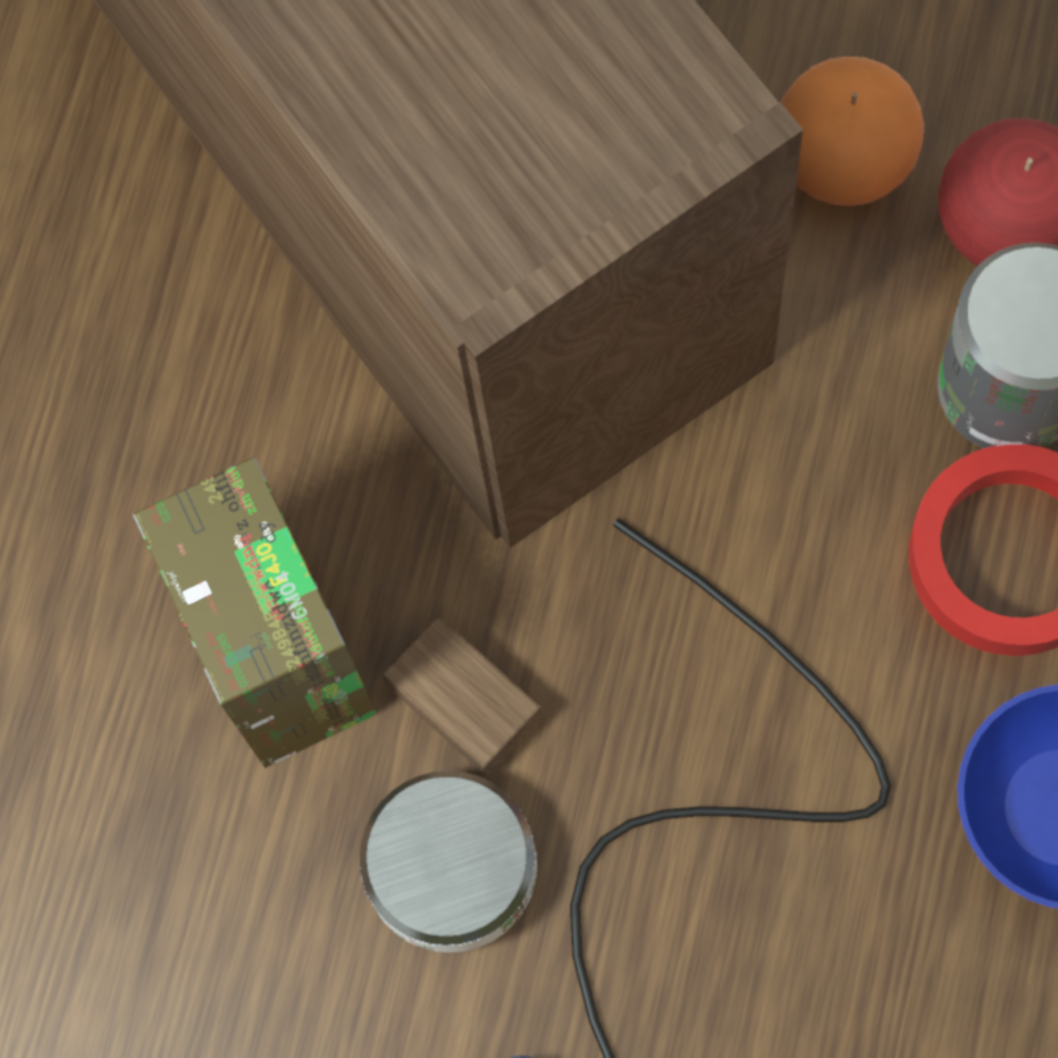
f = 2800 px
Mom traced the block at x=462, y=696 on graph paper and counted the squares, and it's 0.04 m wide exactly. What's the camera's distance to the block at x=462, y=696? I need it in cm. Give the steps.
True size = 4.0 cm (as stated)
Edge pixels: (432, 728), (491, 663)
Apparent size = √((491 - 432)² + (728 - 663)²) = 88 px
Depth = focal length · true size / apparent size = 2800 · 4.0 / 88 = 127.3 cm
